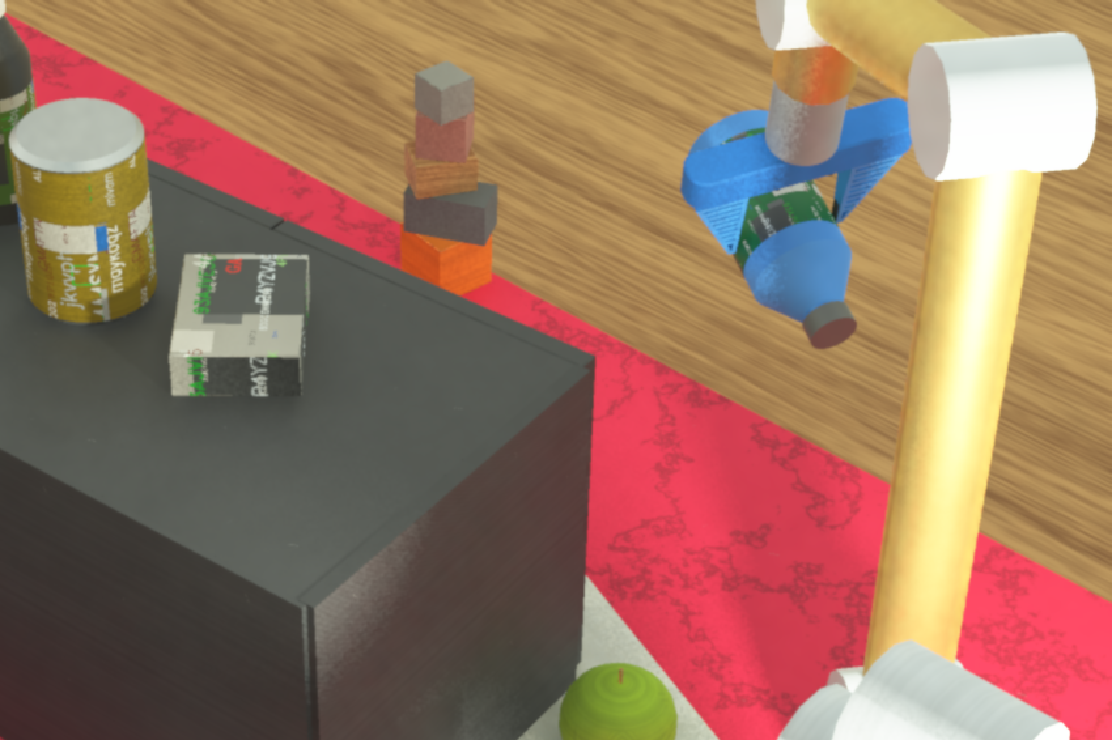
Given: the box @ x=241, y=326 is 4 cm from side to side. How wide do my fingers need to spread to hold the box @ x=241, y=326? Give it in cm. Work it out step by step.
Real size = 4.0 cm (given)
No estimate is needed, so the answer is 4.0 cm.
